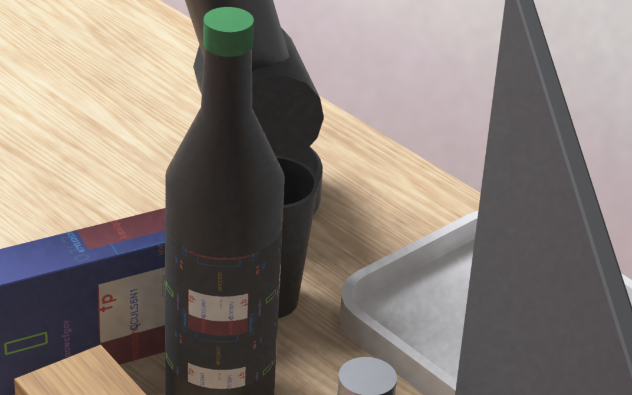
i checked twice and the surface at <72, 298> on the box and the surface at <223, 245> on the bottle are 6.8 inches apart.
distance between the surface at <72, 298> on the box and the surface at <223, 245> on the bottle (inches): 6.8
